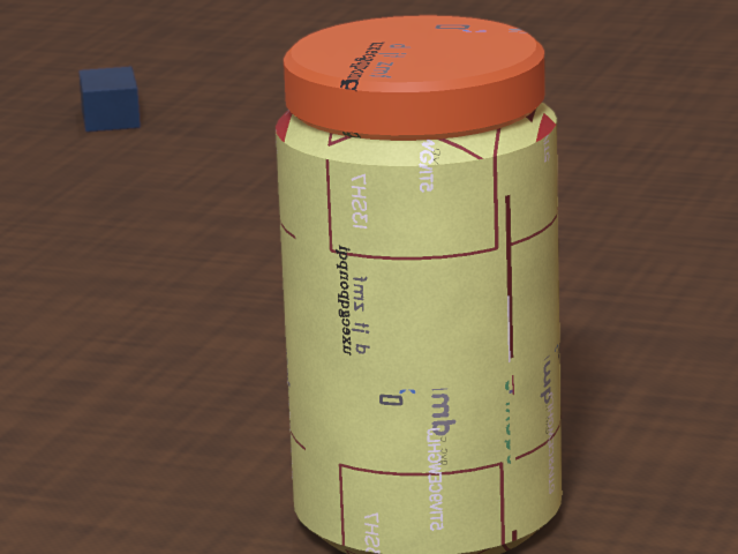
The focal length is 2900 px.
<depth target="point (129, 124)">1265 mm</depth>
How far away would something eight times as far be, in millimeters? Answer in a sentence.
That would be 10120 mm.

